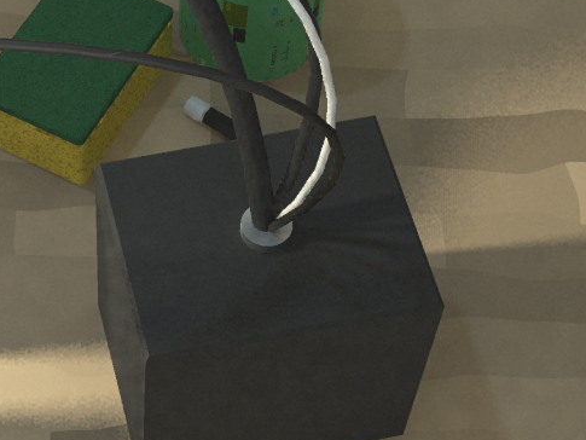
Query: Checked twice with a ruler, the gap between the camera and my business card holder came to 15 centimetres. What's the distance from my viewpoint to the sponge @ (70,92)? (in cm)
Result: about 82.1 centimetres
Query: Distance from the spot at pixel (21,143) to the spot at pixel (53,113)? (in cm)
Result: about 3 centimetres
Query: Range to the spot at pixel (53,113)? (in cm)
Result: about 81.3 centimetres
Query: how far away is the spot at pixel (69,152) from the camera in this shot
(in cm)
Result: about 81.8 centimetres
